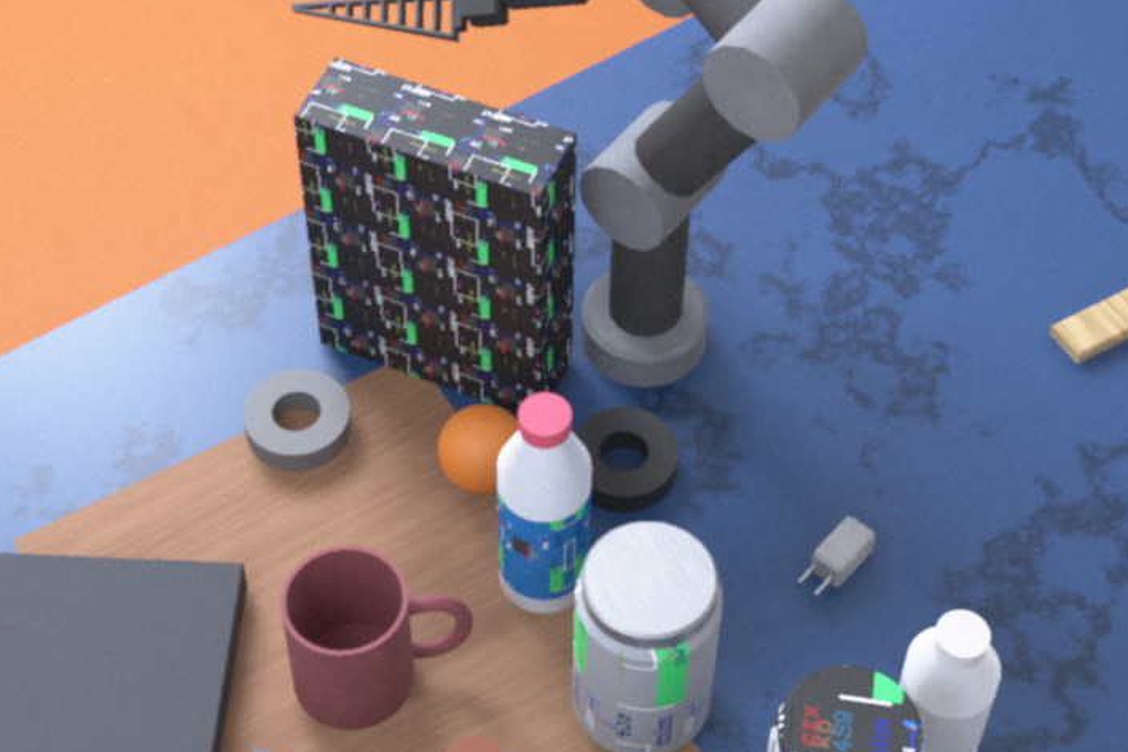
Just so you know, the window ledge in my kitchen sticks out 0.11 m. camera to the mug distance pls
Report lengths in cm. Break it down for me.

True size ≈ 9.9 cm
Edge pixels: (292, 570), (411, 683)
Size in the image = √((411 - 292)² + (683 - 570)²) = 164 px
Focal length ≈ 2190 px
Distance = focal length × true size / size in the image = 2190 × 9.9 / 164 = 132.2 cm
